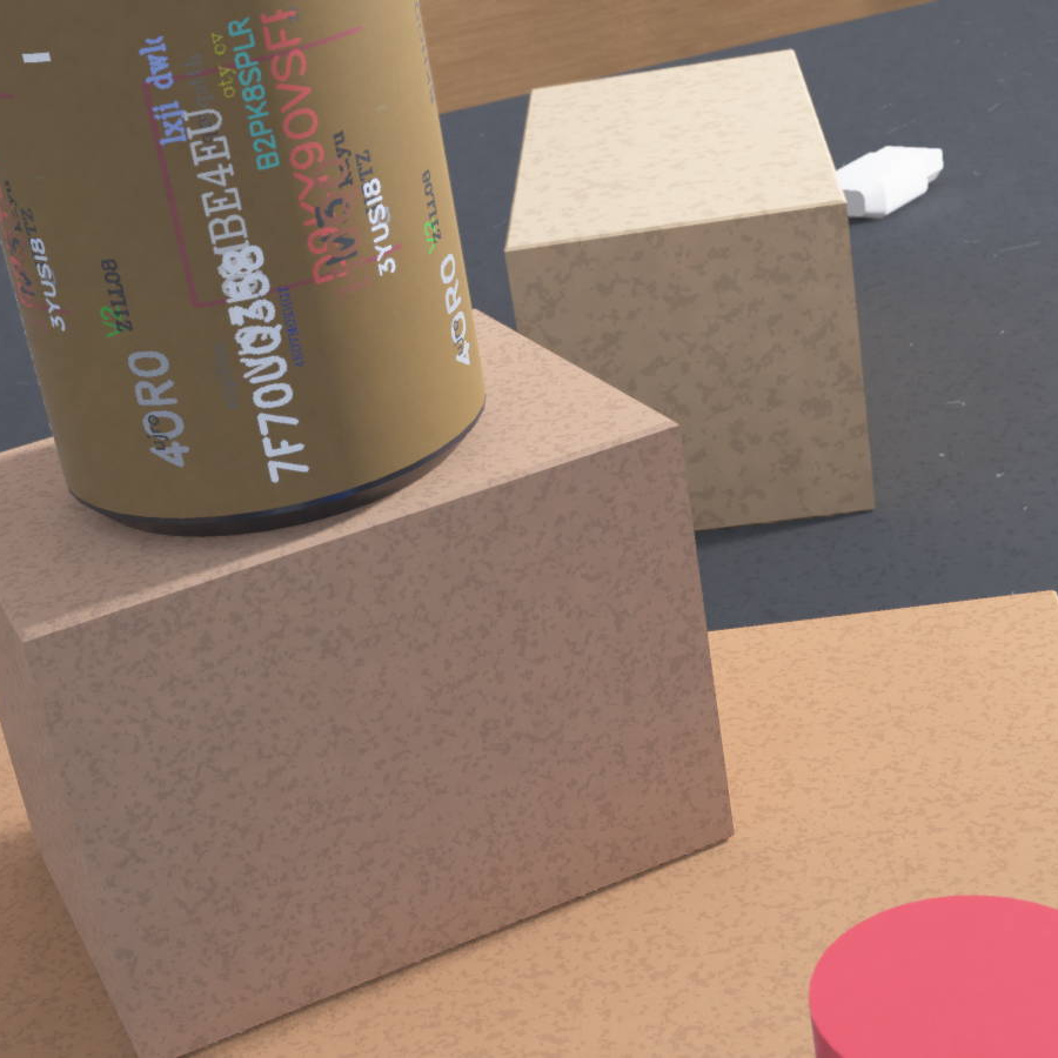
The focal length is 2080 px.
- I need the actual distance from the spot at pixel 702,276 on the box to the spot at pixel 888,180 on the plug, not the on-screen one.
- 26.6 centimeters
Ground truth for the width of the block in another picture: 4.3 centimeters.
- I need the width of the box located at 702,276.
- 8.4 centimeters
